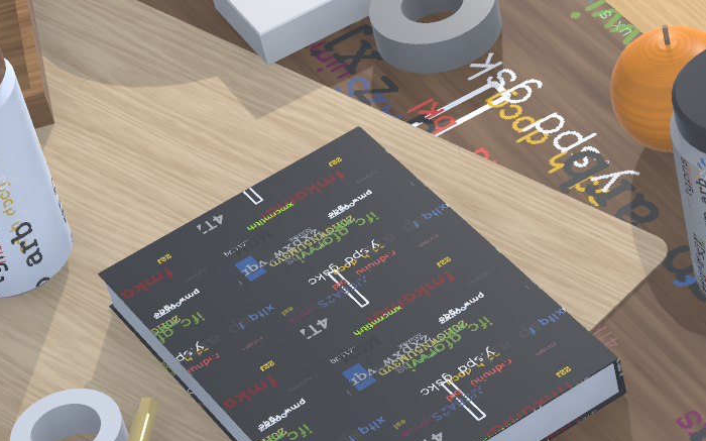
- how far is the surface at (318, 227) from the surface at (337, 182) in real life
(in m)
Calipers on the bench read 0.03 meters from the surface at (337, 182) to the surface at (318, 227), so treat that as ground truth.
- Using the given value, 0.03 meters.
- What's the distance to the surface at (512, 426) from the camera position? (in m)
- 1.25 meters.
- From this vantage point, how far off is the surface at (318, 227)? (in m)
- 1.36 meters from the camera.
